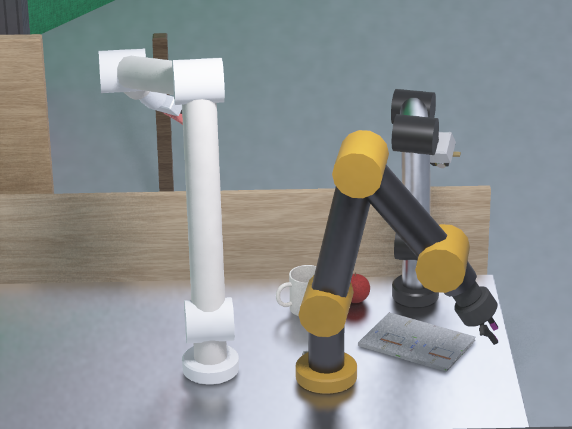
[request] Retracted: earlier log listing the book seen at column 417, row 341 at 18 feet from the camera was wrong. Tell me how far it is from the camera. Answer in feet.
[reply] Roughly 13.4 feet.
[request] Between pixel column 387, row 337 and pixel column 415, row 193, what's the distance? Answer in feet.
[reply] Roughly 1 foot.
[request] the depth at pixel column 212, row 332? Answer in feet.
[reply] Roughly 12.8 feet.
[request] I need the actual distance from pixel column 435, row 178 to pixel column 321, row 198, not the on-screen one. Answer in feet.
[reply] Roughly 6.6 feet.
